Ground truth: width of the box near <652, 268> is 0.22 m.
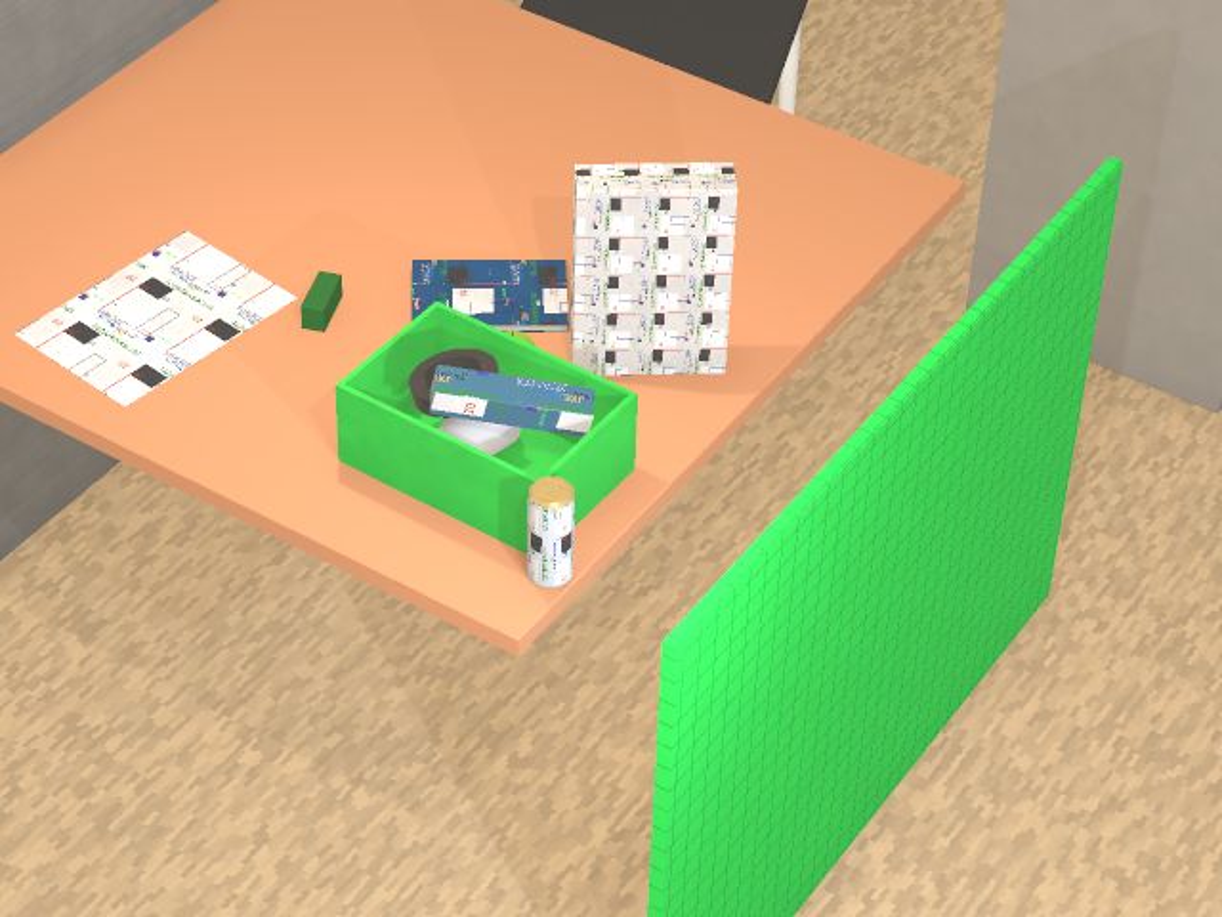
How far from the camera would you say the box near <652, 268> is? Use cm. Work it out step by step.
Real span ~ 22.0 cm, as given
Edge pixels: (573, 269), (732, 269)
Span in pixels = 732 - 573 = 159 px
Focal length ~ 2970 px
Depth = focal length * real span / span in pixels = 2970 * 22.0 / 159 = 410.9 cm
